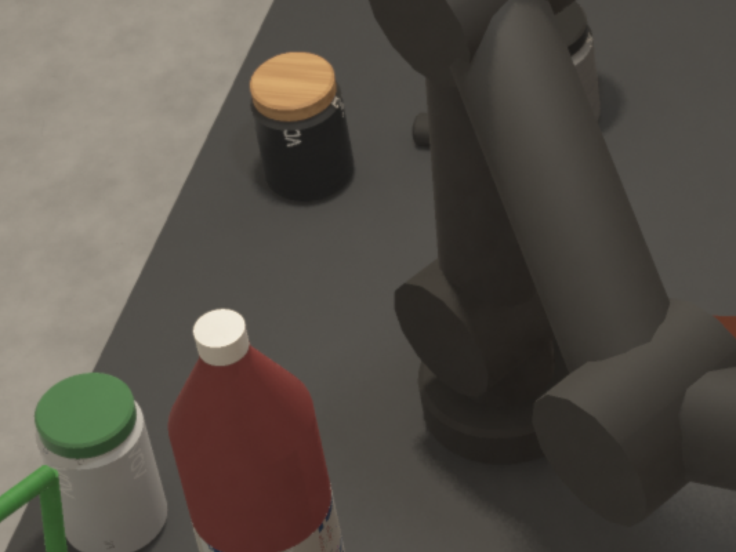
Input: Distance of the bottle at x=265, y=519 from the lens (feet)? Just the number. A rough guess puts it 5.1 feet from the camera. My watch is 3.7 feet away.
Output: 6.2
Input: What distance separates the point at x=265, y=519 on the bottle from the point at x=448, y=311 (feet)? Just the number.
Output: 0.8
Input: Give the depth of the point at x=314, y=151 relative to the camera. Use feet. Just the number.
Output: 7.5
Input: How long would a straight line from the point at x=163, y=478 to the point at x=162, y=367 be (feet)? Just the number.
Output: 0.3
